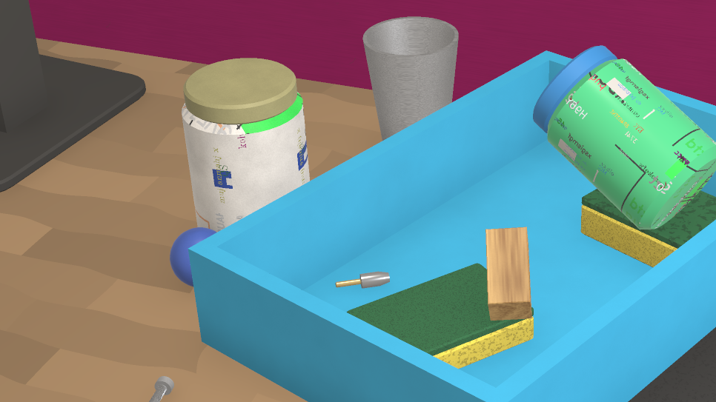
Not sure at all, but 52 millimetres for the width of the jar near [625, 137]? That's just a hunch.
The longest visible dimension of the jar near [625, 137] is 128 millimetres.
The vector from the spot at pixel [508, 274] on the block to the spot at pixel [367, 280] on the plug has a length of 131 millimetres.
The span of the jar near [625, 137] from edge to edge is 77 millimetres.
